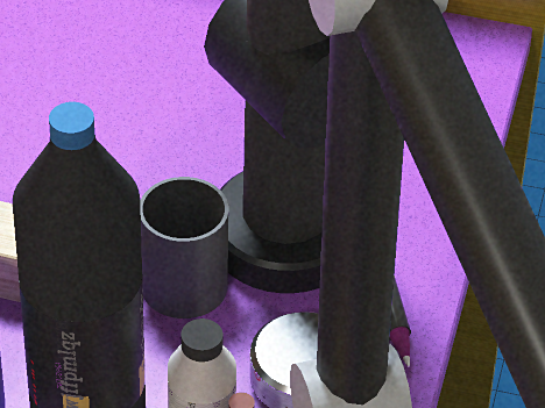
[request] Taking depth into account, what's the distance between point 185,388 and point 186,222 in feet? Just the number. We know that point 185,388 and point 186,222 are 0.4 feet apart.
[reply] 0.4
